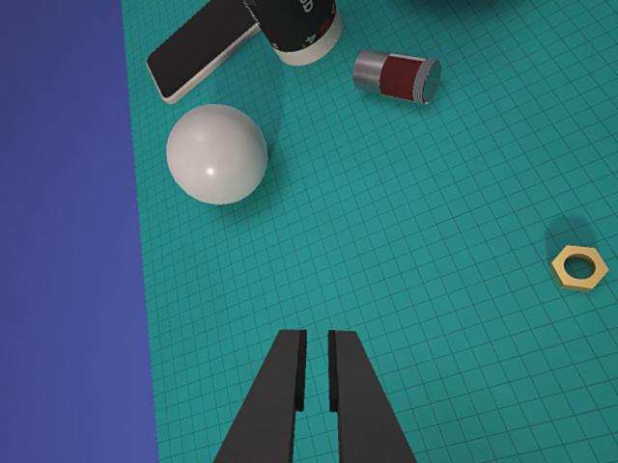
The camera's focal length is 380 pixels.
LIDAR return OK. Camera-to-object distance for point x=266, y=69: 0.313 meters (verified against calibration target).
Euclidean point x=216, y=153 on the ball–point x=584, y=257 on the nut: 0.201 meters
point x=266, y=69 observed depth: 0.313 meters
